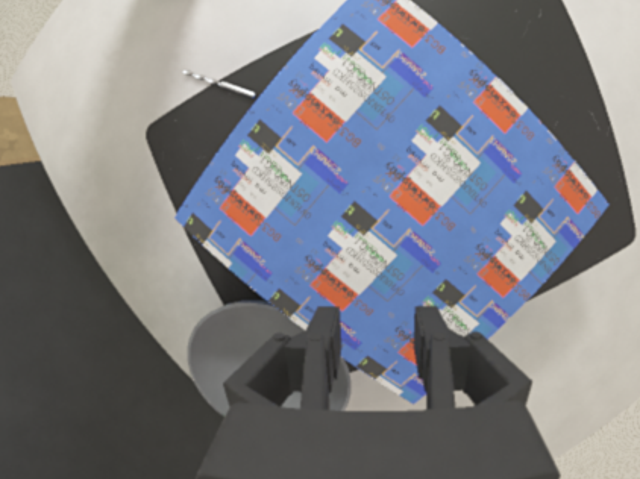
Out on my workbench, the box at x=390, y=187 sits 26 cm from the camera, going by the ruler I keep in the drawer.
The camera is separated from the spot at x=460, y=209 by 25.6 cm.
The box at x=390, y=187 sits 26 cm from the camera.
